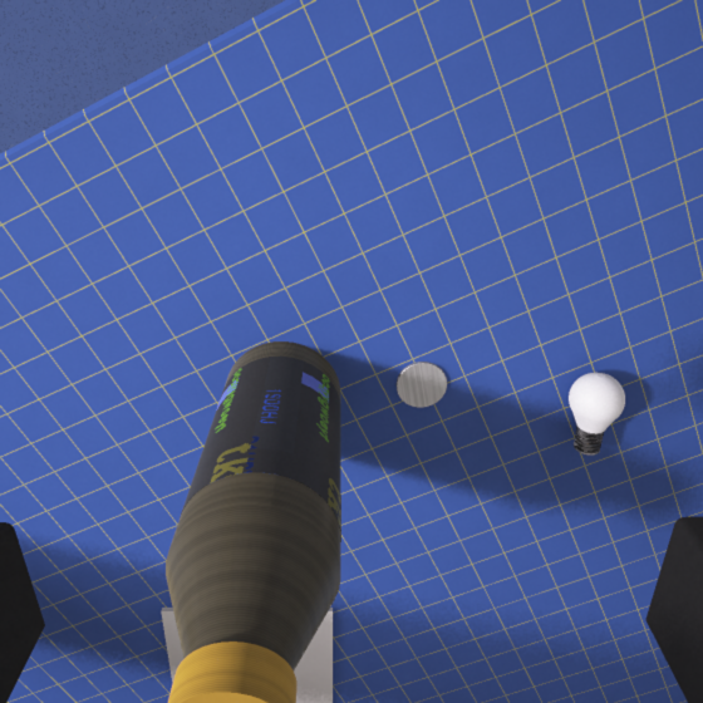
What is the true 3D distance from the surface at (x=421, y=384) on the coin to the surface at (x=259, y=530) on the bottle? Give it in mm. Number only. 130
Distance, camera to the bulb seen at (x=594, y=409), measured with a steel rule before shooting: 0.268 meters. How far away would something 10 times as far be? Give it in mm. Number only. 2680
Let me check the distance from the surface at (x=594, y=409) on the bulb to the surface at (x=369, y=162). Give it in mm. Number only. 139
